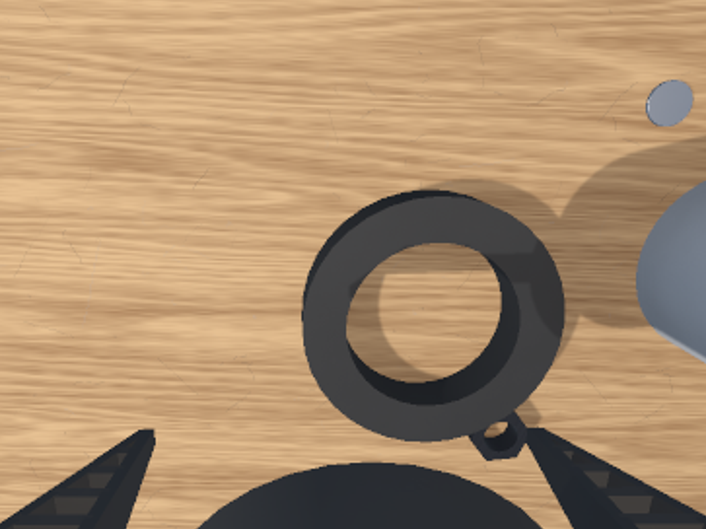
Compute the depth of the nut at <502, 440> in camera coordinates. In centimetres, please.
Around 28.7cm

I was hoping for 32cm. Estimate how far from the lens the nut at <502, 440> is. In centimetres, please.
Around 28.7cm

